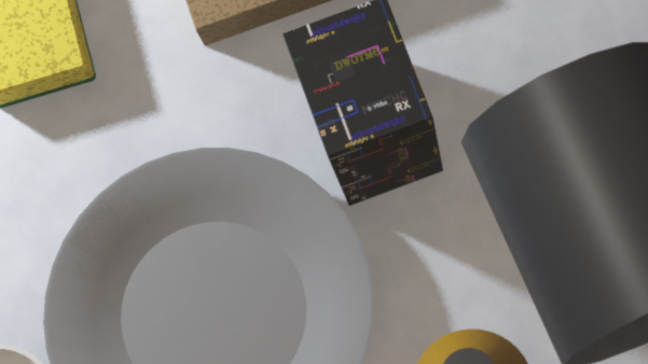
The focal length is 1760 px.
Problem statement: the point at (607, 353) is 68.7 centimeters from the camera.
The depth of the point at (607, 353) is 68.7 centimeters.
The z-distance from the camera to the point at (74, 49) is 101.2 centimeters.
